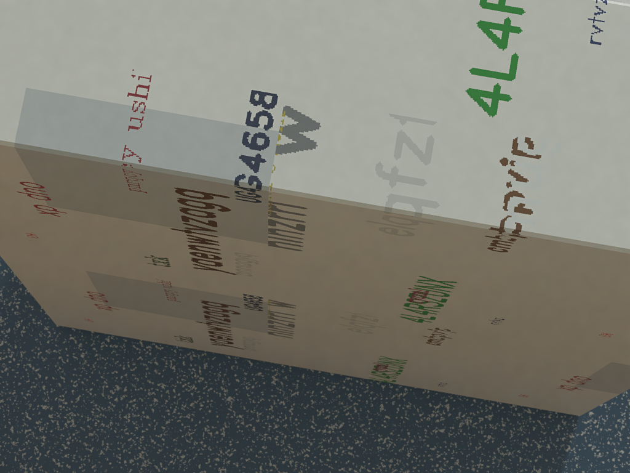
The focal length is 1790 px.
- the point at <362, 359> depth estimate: 60.6 cm
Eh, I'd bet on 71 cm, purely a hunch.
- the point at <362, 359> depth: 60.6 cm
